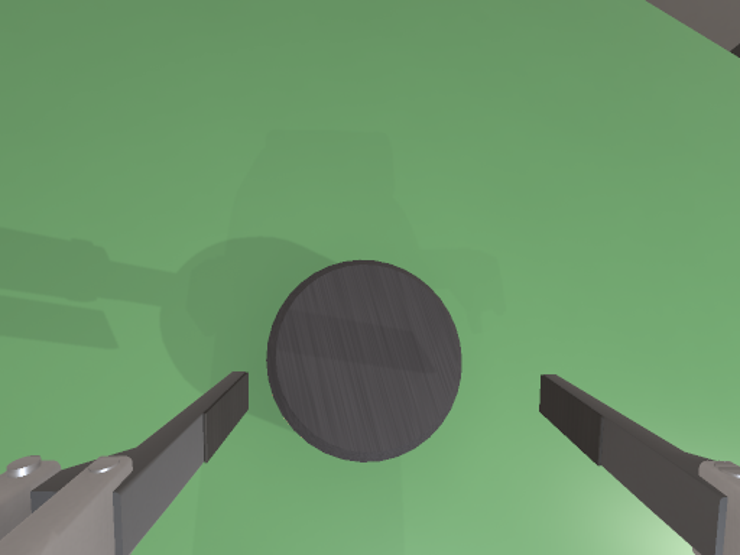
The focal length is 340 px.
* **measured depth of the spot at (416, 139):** 23 cm
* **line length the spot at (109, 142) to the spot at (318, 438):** 20 cm
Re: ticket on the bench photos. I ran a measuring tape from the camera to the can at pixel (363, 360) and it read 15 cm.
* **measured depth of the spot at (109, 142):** 20 cm
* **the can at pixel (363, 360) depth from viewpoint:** 15 cm
